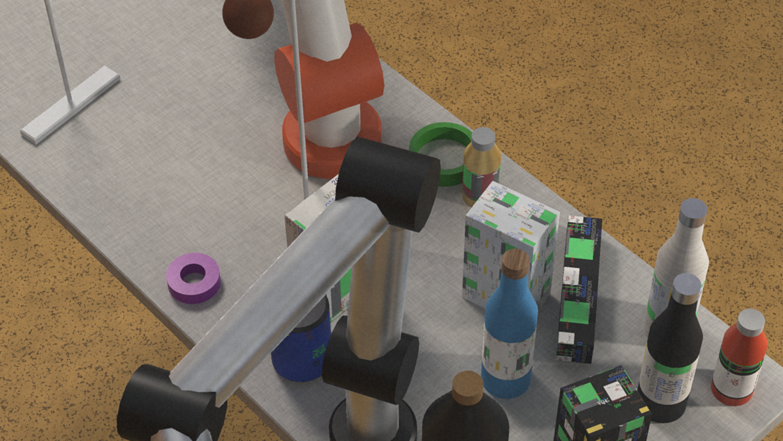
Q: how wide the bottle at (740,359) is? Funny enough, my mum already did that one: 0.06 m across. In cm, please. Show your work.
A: True size ≈ 6.0 cm (as stated)
There's nothing to calculate: the width is 6.0 cm.
